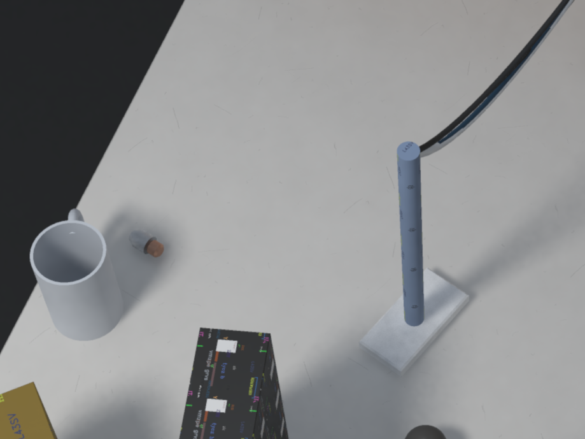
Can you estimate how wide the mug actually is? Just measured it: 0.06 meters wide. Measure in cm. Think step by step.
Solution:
Actual size = 6.0 cm, as given
No estimate is needed, so the answer is 6.0 cm.
